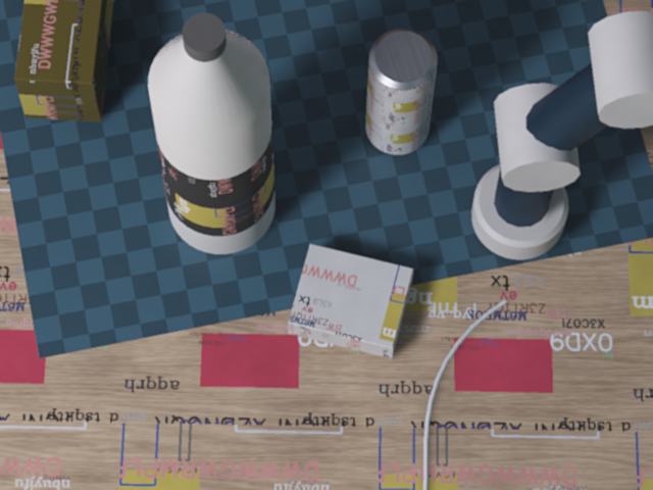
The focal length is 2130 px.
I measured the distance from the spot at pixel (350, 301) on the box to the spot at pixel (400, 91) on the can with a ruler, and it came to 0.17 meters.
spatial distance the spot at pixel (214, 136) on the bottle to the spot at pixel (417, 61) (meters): 0.21
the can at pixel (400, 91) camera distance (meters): 1.62
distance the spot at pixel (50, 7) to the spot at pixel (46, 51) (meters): 0.04
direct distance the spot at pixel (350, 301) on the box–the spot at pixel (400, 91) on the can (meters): 0.17
